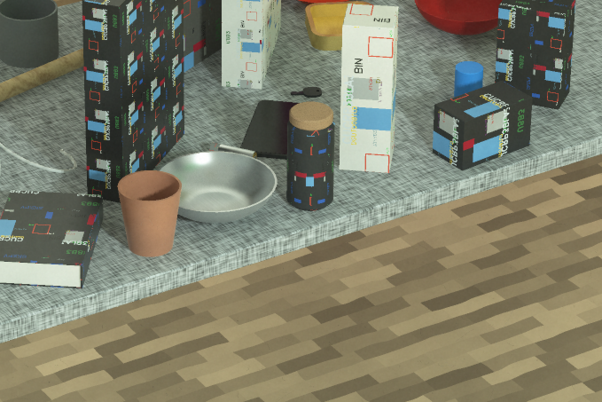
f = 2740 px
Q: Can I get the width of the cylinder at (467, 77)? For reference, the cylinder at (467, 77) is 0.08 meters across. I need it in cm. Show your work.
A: Physical size ~ 8.0 cm, as given
No estimate is needed, so the answer is 8.0 cm.
